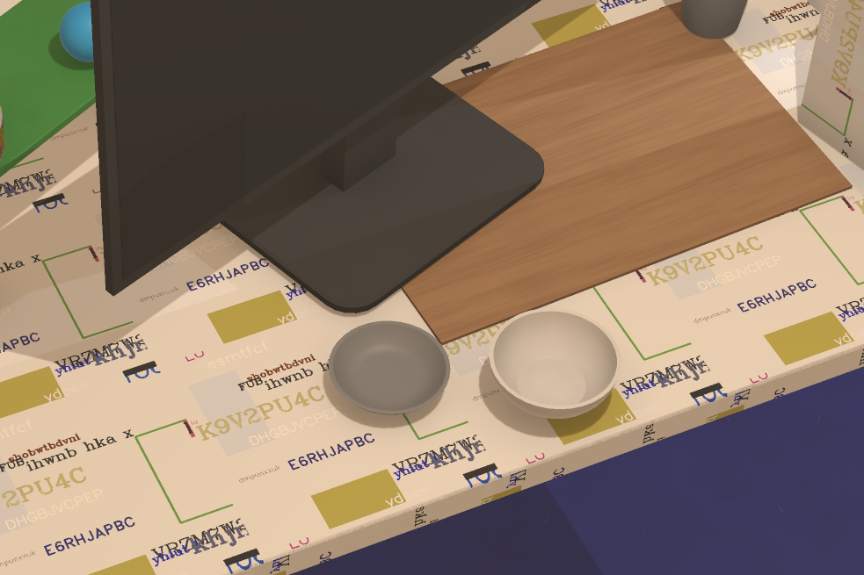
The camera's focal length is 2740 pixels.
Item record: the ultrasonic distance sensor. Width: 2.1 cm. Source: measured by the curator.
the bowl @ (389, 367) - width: 8 cm.
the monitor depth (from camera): 187 cm.
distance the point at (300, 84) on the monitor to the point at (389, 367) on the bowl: 21 cm.
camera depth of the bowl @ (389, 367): 192 cm.
